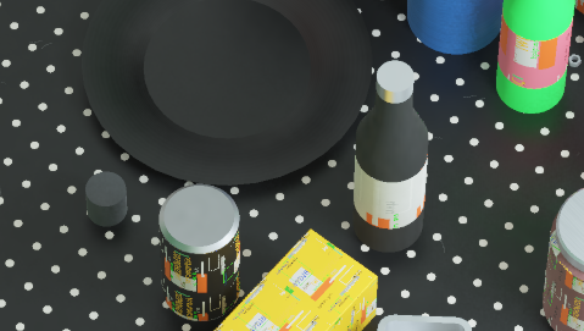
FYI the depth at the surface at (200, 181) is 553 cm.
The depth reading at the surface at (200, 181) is 553 cm.
